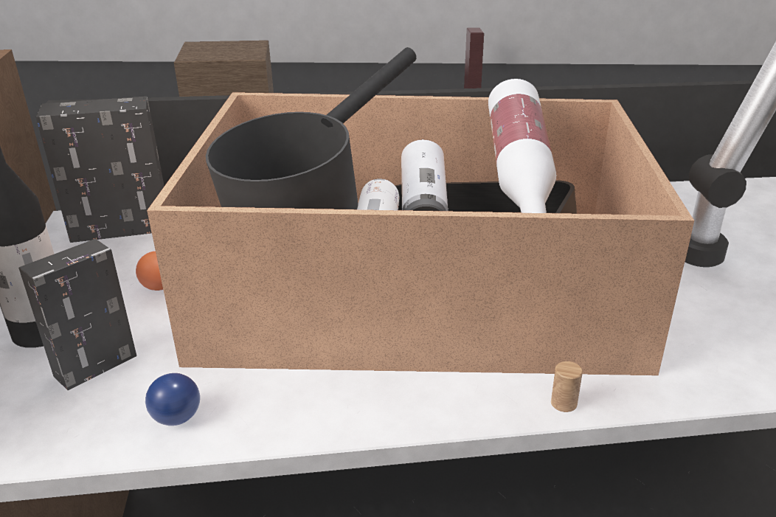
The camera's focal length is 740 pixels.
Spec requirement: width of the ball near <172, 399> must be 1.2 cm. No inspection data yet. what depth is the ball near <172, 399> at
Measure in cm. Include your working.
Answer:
Physical size ≈ 5.6 cm
Edge pixels: (145, 399), (199, 399)
Size in pixels = 199 − 145 = 54 px
Distance = focal length × physical size ÷ size in pixels = 740 × 5.6 ÷ 54 = 76.7 cm
